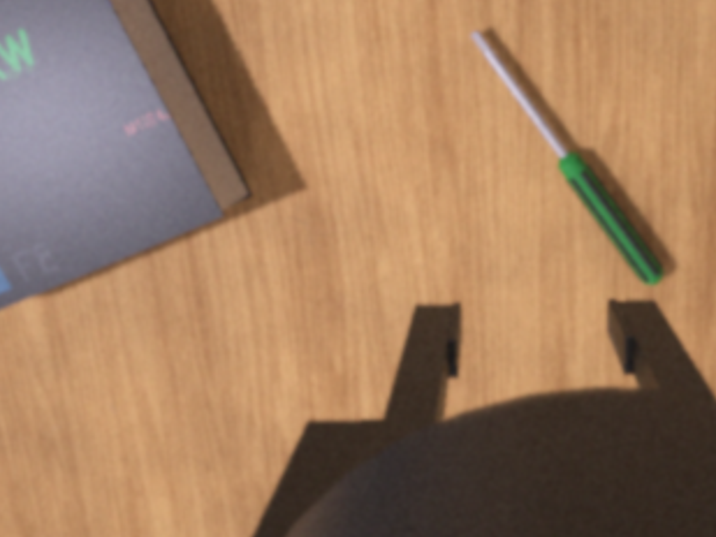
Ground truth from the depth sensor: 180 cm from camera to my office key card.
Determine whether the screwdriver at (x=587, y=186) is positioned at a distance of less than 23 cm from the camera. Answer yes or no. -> No
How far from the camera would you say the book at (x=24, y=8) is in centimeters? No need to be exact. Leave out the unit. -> 28
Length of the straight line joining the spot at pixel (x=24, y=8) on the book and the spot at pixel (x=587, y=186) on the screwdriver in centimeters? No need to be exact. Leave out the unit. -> 25
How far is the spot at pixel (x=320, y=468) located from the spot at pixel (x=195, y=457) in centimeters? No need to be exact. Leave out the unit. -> 31
